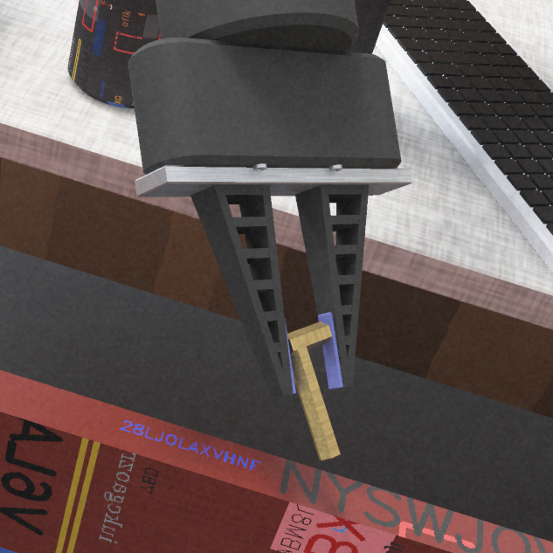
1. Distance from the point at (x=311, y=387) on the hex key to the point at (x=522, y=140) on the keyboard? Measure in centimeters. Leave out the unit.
55.3
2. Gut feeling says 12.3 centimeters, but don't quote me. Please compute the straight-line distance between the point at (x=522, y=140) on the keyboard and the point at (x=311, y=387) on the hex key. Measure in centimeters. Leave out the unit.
55.3
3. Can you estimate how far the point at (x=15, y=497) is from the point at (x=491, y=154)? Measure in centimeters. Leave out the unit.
54.1
